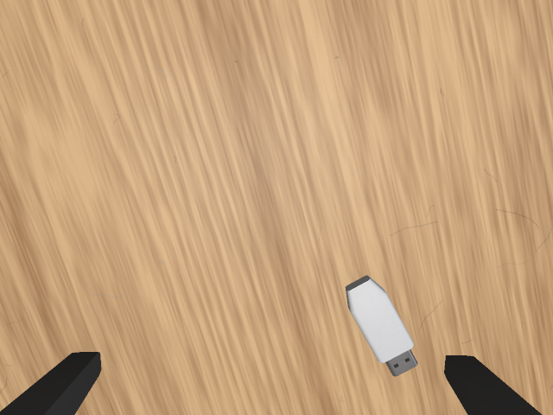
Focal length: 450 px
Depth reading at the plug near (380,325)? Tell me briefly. Somewhere near 126 millimeters.
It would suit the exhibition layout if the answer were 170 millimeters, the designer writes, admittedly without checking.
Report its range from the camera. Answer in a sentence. The plug near (380,325) sits about 126 millimeters away.
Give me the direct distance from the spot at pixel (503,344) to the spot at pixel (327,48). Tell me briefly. approx 101 millimeters
